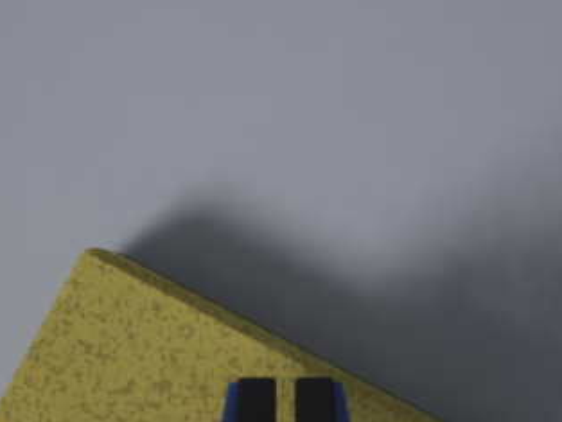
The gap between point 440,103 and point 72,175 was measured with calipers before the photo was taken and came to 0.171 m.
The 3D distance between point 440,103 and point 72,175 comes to 0.171 m.
